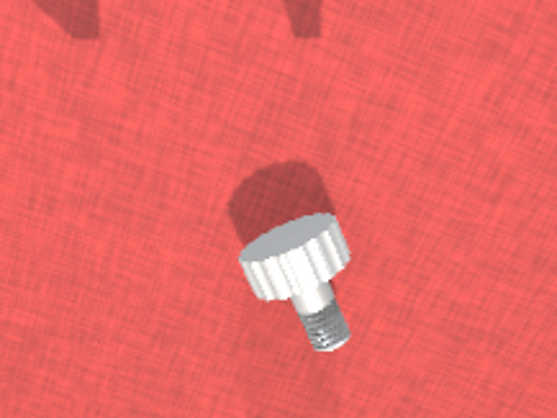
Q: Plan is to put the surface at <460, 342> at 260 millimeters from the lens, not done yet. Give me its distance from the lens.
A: approx. 264 millimeters
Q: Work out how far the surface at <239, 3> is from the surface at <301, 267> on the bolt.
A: approx. 95 millimeters
